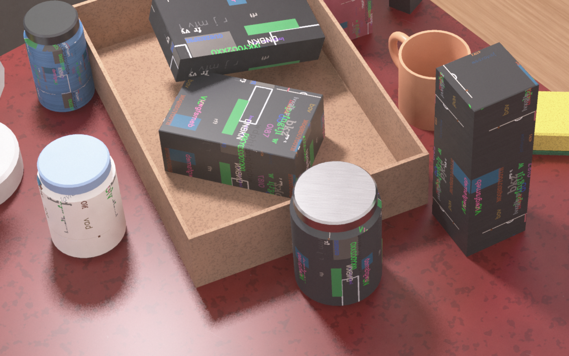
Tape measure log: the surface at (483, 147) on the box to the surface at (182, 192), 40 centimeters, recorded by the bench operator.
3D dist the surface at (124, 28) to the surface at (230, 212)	34 centimeters
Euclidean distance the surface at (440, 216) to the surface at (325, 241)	21 centimeters
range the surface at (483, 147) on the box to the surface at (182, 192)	40 centimeters
